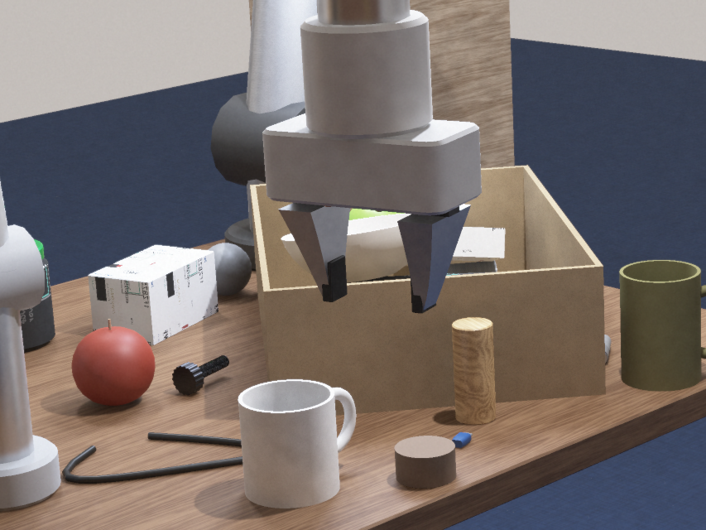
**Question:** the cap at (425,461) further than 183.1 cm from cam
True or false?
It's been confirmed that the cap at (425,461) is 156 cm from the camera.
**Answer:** false

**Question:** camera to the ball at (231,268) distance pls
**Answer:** The camera is 208.2 cm from the ball at (231,268).

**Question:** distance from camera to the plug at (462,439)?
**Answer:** That's 164.6 cm.

